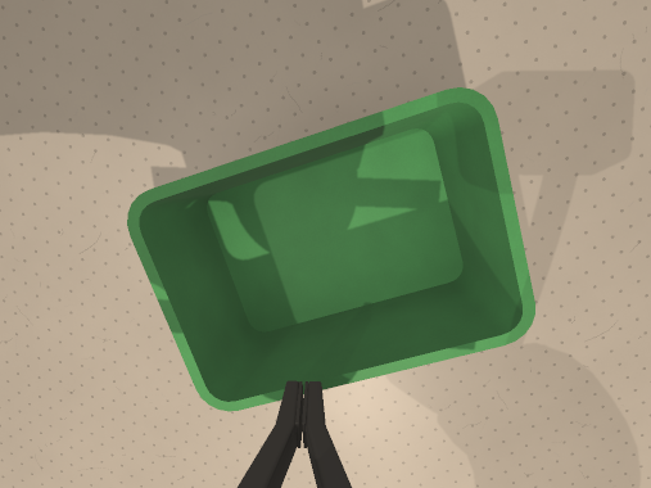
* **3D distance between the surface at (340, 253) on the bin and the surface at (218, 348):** 83 mm
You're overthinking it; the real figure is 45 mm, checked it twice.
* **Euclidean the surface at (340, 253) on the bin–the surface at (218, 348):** 45 mm
